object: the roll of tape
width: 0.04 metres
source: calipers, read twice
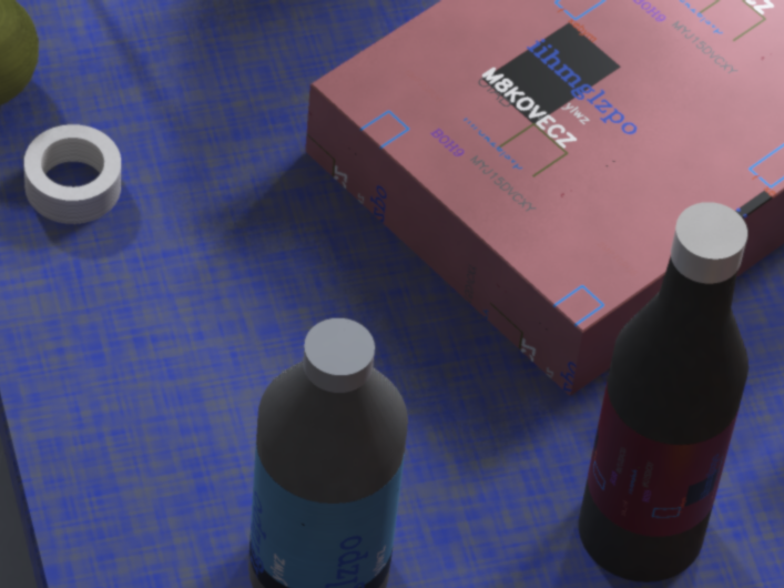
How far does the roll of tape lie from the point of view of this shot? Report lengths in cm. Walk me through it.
Real size ≈ 4.0 cm (as stated)
Opposite edges: (24, 174), (120, 174)
Size in the image = 120 - 24 = 96 px
Focal length ≈ 3400 px
Depth = focal length × real size / size in the image = 3400 × 4.0 / 96 = 141.7 cm
